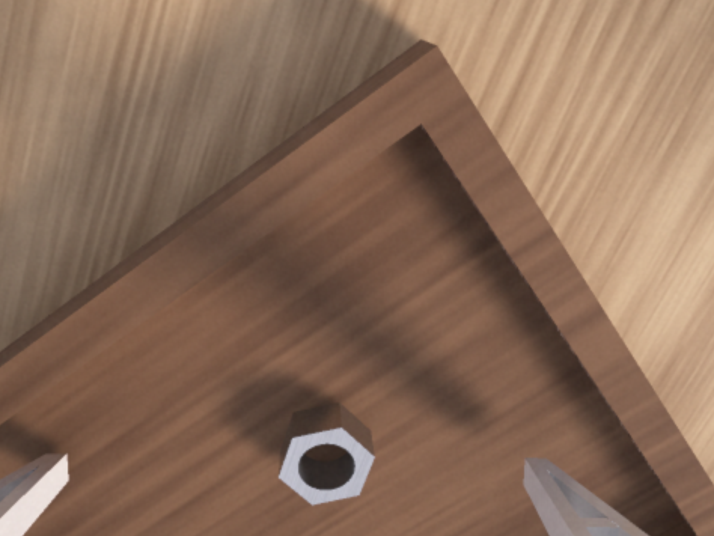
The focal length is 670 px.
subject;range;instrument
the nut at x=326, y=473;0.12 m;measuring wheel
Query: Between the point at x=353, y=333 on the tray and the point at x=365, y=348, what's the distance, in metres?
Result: 0.004 m
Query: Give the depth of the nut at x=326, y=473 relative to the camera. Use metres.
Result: 0.12 m
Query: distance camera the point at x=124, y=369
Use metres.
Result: 0.113 m
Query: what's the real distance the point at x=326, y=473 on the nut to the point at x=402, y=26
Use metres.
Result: 0.077 m
